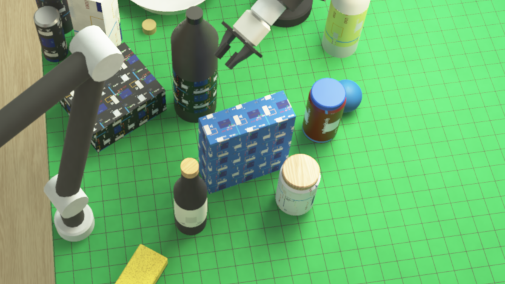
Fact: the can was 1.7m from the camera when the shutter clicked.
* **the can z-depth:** 1.7m
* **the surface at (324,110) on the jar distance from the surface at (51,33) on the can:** 0.57m
